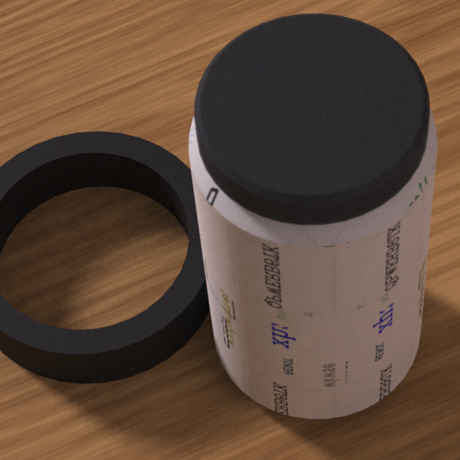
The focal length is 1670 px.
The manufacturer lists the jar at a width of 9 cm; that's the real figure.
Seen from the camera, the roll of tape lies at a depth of 80 cm.
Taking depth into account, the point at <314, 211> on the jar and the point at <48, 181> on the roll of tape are 24 cm apart.
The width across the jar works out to 9 cm.
